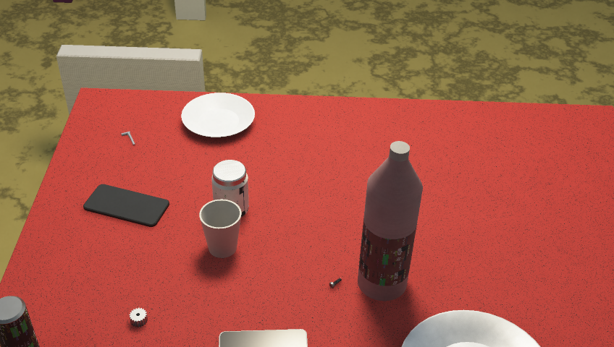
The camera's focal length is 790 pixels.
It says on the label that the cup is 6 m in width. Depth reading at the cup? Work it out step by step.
6 m can't be right, so I'll go by the picture.
Physical size ~ 6.3 cm
Endpoints: (203, 228), (239, 228)
Size in pixels = 239 - 203 = 36 px
Distance = focal length * physical size / size in pixels = 790 * 6.3 / 36 = 138.2 cm
